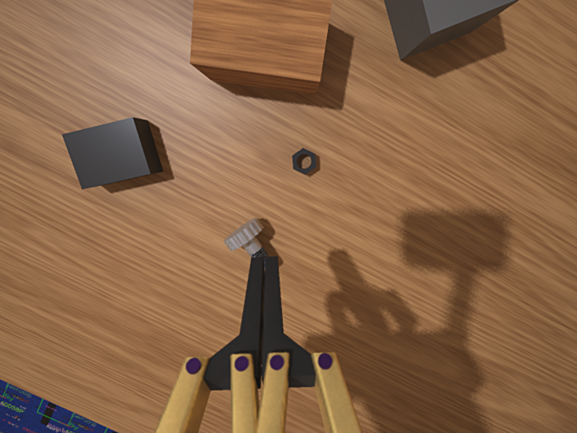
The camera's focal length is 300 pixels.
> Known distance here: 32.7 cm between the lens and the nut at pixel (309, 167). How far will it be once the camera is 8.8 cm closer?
23.9 cm.
